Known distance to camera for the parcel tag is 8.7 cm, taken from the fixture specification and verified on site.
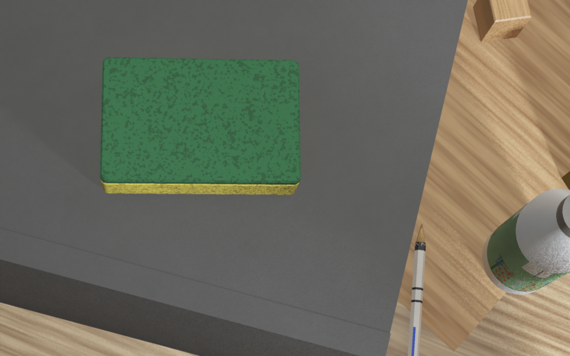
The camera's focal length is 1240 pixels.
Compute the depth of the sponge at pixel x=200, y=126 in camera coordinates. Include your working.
True size ≈ 7.4 cm
Opposite edges: (200, 193), (202, 59)
Size in pixels = √((202 − 200)² + (193 − 59)²) = 134 px
Distance = focal length × true size / size in pixels = 1240 × 7.4 / 134 = 68.5 cm
